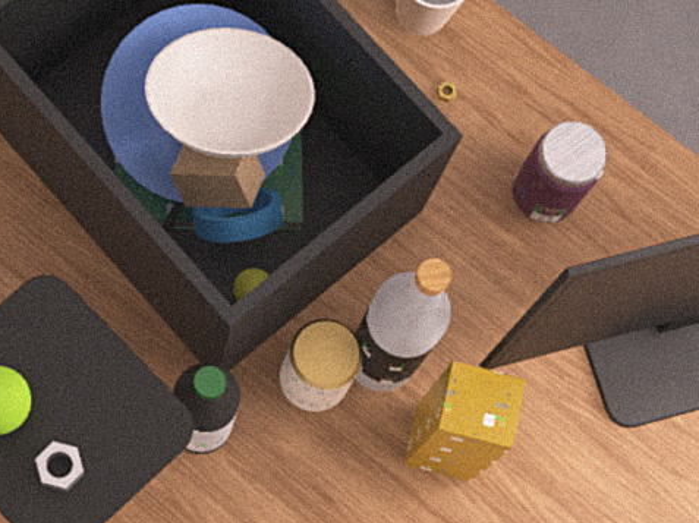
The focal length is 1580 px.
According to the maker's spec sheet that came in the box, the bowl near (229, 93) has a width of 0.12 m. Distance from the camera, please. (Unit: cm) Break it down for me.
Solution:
True size: about 12.0 cm (from the question)
Opposite edges: (147, 93), (312, 93)
Size in pixels = 312 - 147 = 165 px
Distance = focal length * true size / size in pixels = 1580 * 12.0 / 165 = 114.9 cm
